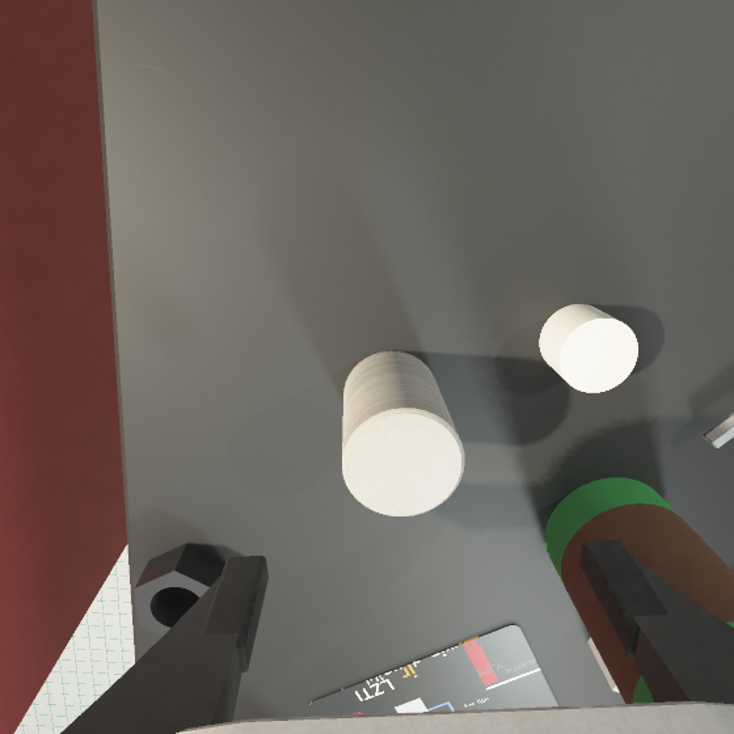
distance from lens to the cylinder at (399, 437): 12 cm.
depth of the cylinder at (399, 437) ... 12 cm.
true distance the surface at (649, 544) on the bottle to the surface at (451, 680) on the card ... 10 cm.
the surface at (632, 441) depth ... 17.1 cm.
